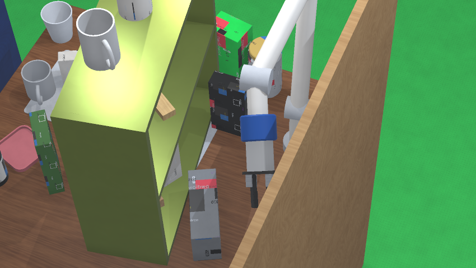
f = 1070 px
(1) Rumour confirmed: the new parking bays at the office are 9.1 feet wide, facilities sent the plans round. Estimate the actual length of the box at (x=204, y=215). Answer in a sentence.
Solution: The longest visible dimension of the box at (x=204, y=215) is 0.7 feet.
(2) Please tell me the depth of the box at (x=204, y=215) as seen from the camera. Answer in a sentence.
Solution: The distance between the lens and the box at (x=204, y=215) is 7.6 feet.
